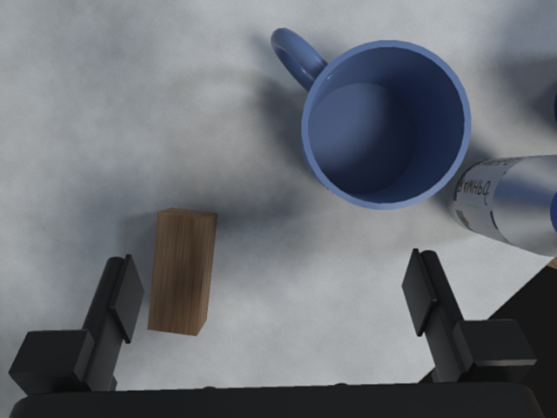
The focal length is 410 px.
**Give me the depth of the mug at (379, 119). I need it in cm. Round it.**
About 26 cm

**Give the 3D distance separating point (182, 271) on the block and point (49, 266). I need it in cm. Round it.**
About 11 cm

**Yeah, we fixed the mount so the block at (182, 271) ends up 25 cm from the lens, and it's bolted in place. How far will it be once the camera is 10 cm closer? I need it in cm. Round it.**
15 cm

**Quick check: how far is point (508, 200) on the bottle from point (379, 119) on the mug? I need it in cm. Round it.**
About 10 cm

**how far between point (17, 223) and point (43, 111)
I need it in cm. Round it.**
About 8 cm

